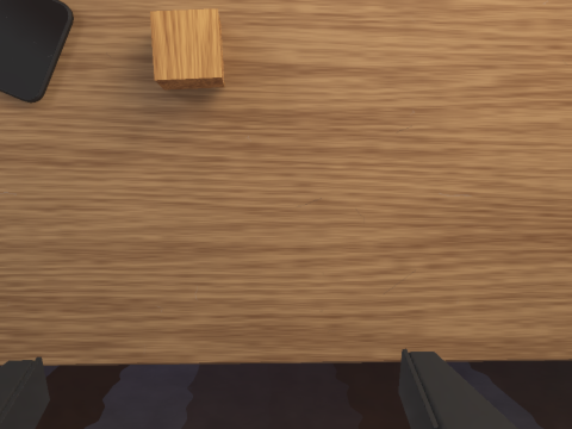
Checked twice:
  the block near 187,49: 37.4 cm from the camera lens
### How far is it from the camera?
37.4 cm

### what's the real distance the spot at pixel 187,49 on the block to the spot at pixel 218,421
67.8 cm

